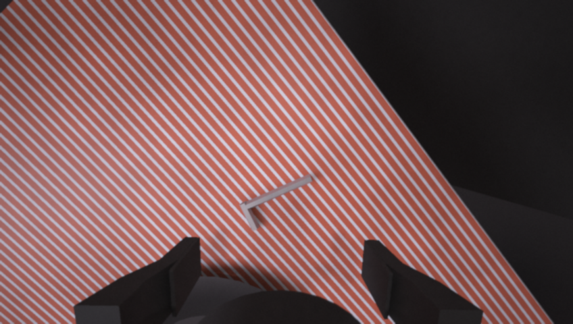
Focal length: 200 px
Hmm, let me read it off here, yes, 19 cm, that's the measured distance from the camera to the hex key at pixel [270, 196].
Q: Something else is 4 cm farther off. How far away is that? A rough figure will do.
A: 23 cm
